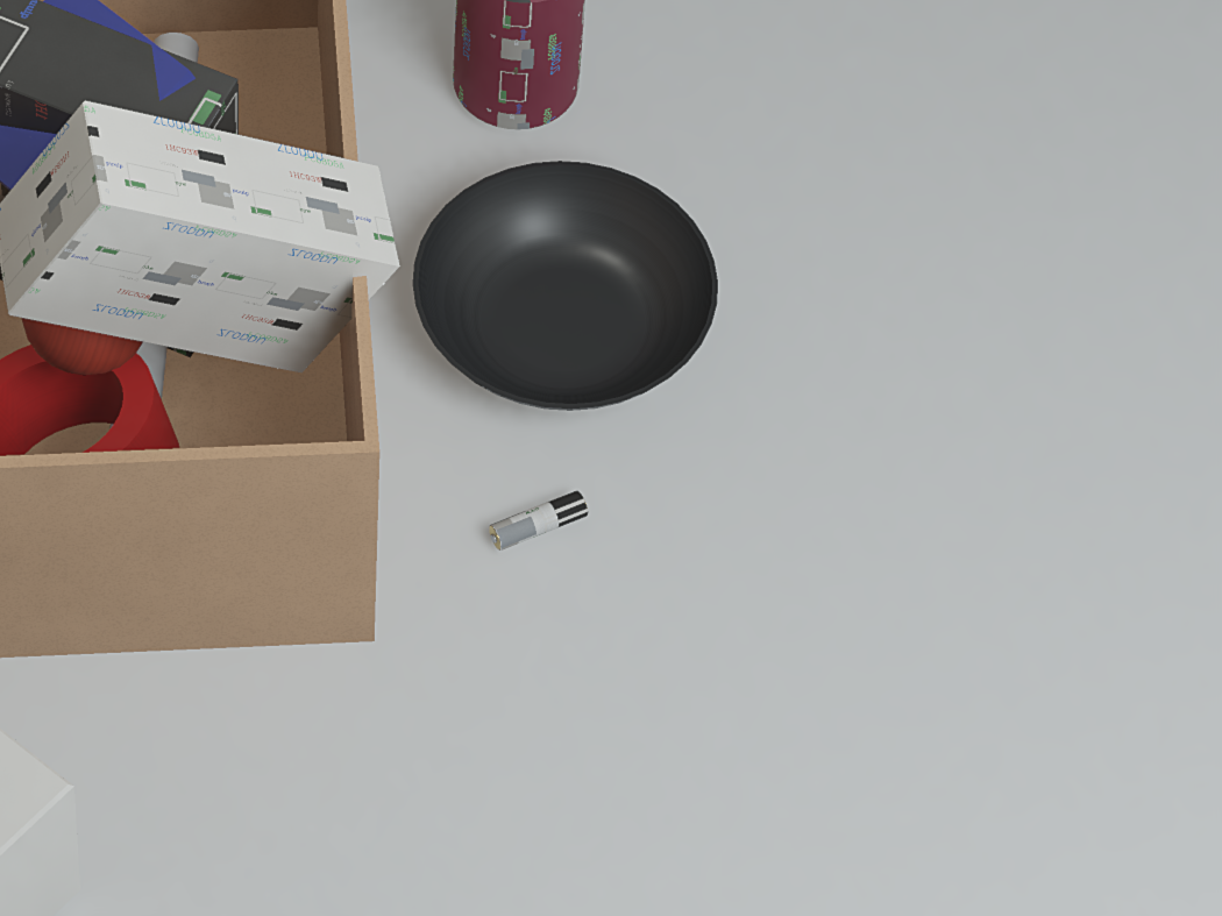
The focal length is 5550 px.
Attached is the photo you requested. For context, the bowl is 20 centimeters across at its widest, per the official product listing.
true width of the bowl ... 20 centimeters
